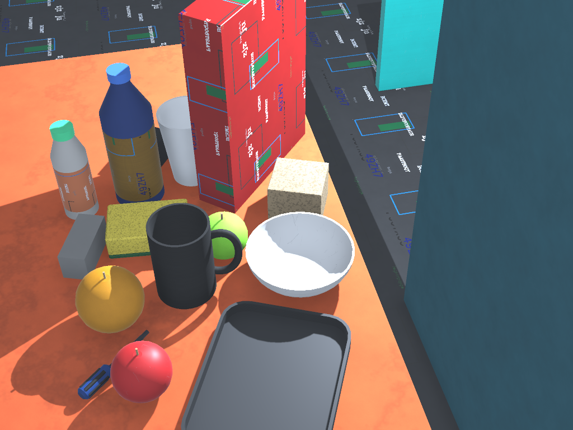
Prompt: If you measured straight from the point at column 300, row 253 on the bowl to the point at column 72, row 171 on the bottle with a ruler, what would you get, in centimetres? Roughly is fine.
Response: 32 centimeters

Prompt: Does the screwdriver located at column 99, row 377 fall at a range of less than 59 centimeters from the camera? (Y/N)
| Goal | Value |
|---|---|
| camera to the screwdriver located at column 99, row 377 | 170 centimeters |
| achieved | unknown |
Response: N

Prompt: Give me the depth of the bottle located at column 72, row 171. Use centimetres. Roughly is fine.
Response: 107 centimeters

